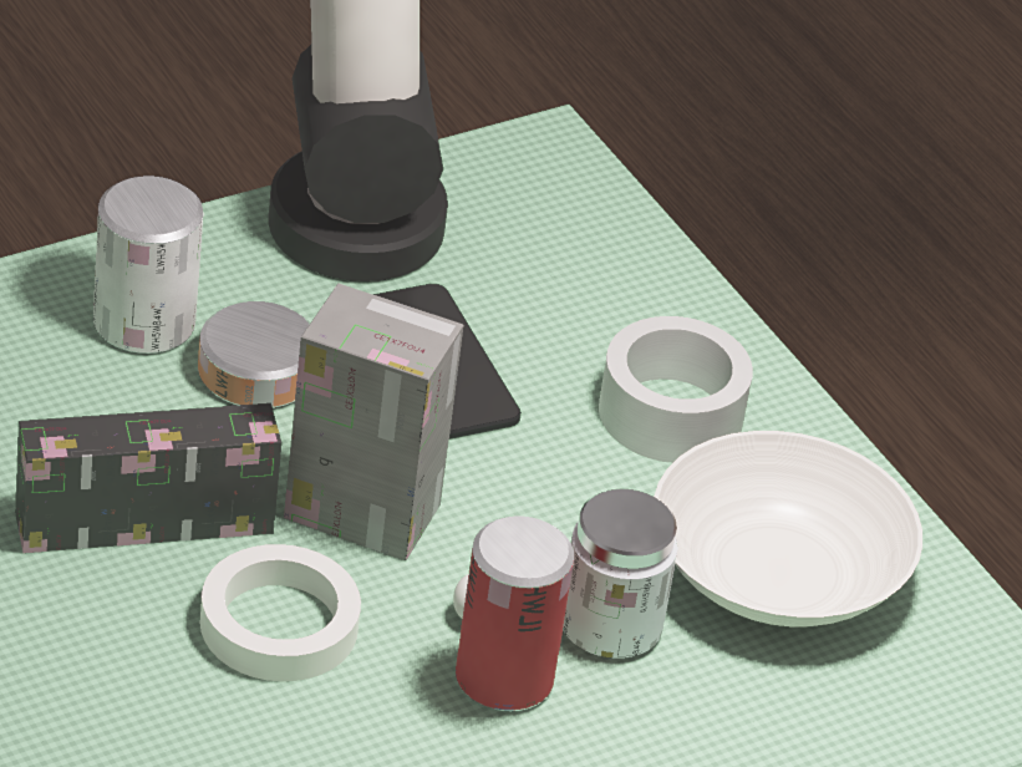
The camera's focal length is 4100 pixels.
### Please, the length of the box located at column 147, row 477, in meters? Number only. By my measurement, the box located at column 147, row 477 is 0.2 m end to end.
0.2

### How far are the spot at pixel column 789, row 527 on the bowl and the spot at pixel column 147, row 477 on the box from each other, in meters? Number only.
0.5

